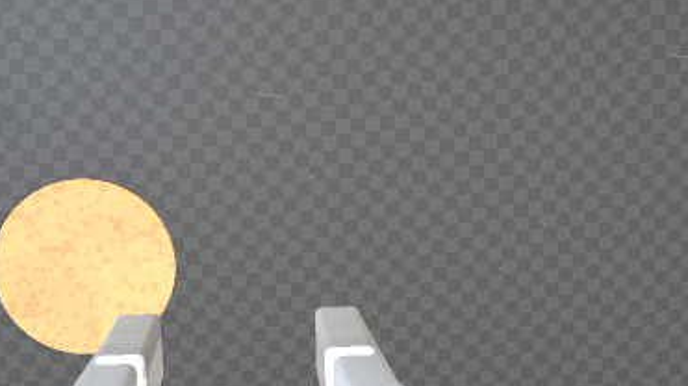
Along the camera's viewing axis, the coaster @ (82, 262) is 33.2 centimeters out.
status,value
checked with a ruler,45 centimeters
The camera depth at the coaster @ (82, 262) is 45 centimeters.
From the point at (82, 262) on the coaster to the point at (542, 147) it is 35.7 centimeters.
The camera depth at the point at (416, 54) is 46.9 centimeters.
